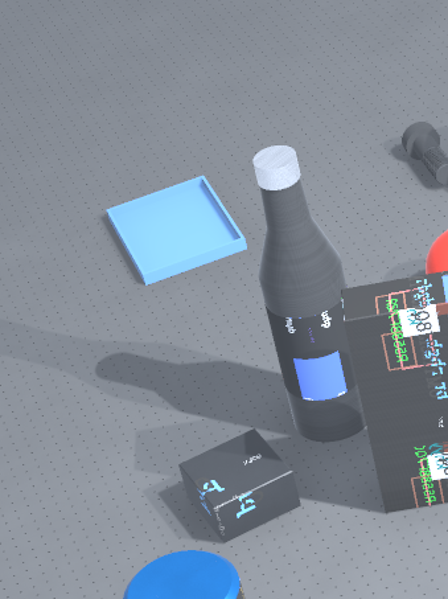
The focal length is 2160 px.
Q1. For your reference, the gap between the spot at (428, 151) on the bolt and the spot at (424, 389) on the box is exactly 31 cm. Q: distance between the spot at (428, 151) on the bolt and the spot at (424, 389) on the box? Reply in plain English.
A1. The stated value is 31 cm.

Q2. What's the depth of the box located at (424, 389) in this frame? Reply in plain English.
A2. 104 cm from the camera.

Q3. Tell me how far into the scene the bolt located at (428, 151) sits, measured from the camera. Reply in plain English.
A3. Depth: 132 cm.

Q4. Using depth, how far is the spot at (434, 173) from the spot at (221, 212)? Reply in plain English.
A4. Straight line: 13 cm.

